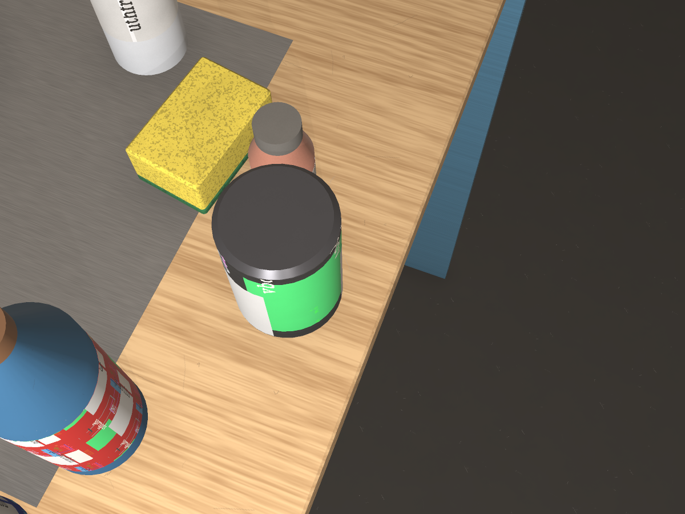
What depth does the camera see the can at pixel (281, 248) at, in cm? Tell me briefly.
Depth: 43.9 cm.
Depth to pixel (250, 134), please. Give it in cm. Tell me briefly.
It's roughly 57.1 cm from the lens.
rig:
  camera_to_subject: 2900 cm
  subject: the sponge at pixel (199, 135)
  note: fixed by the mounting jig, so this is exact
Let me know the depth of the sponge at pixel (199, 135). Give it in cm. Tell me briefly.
It looks closer to 55.1 cm, so I'd double-check that 2900 cm.
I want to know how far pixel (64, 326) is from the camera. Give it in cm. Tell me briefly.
39.3 cm.
